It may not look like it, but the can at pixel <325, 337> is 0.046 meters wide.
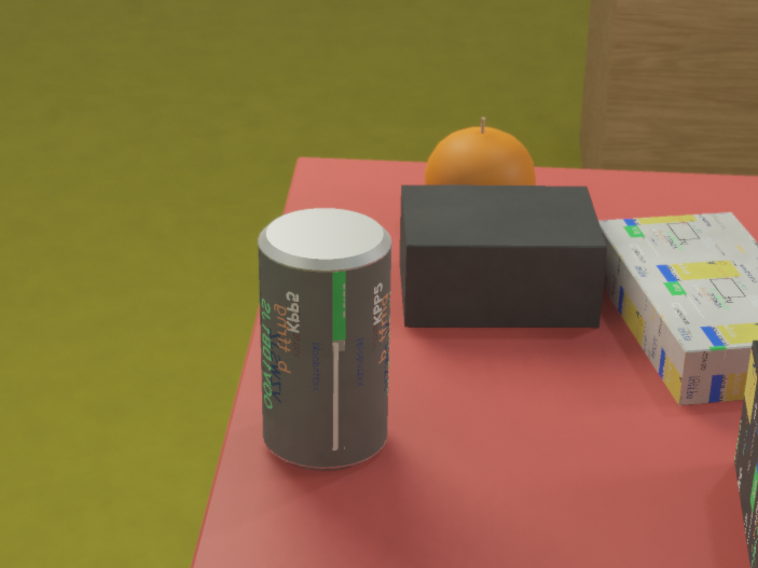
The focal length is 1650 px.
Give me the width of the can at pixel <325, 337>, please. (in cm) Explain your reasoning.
Actual span ≈ 4.6 cm (from the question)
Answer: 4.6 cm
